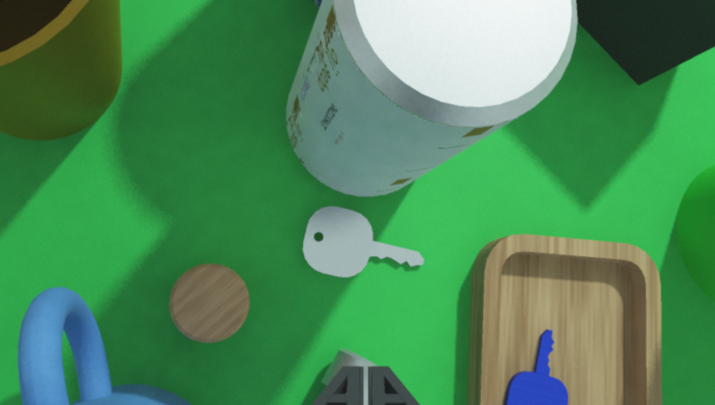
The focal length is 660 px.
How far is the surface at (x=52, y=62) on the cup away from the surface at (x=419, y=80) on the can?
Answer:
0.094 m
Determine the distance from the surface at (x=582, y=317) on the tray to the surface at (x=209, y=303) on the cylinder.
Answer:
0.162 m
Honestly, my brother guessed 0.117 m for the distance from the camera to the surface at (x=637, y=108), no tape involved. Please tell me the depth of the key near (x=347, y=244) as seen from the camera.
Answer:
0.271 m
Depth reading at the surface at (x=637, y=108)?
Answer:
0.313 m
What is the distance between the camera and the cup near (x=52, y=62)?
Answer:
0.169 m
